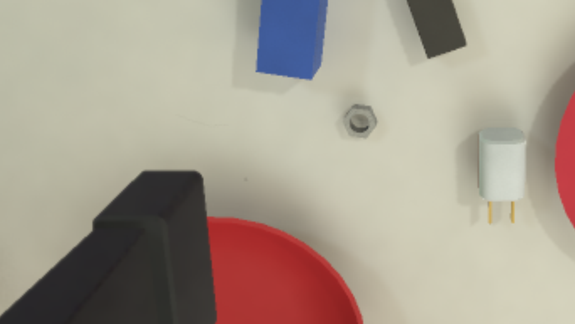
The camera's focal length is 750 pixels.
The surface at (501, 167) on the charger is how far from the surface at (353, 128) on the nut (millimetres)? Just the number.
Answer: 83
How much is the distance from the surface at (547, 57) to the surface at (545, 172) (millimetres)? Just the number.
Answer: 66
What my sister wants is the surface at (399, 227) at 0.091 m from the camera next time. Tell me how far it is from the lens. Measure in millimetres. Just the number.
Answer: 429
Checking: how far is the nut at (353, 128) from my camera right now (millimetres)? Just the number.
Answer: 408
